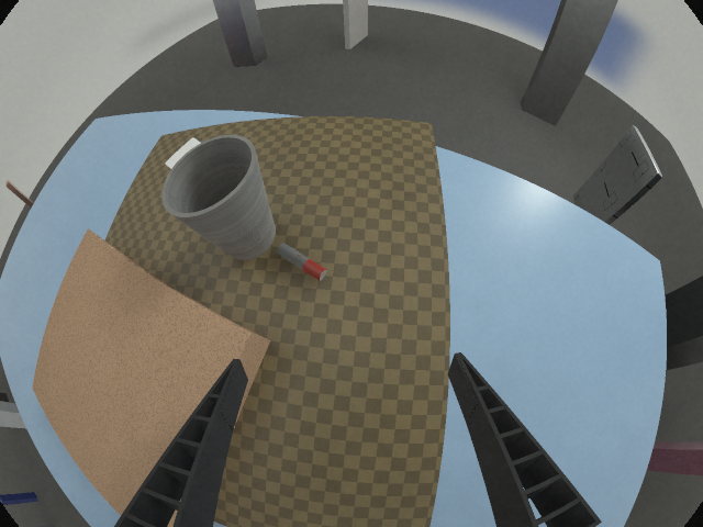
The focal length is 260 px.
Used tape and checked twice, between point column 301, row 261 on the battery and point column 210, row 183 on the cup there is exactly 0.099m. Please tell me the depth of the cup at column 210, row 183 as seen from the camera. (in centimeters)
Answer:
The depth is 18.5 cm.
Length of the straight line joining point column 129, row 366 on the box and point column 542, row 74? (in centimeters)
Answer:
220.7 cm
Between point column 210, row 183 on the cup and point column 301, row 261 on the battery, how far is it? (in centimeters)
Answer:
The stated value is 9.9 cm.
